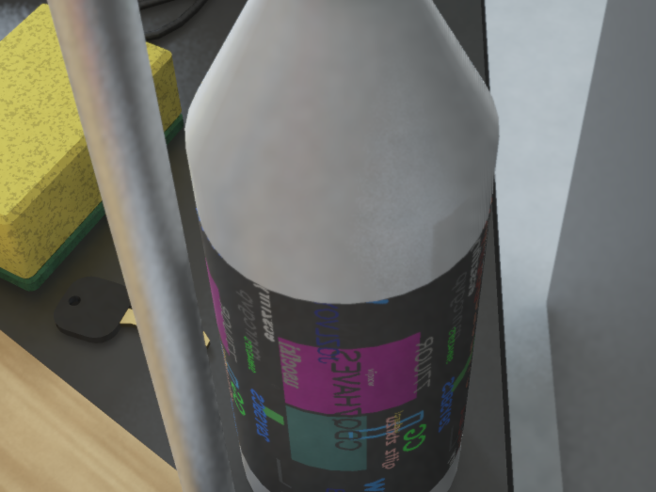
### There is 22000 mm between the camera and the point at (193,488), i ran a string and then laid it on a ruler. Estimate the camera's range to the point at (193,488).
About 291 mm, going by the photo. Is 22000 mm a typo?

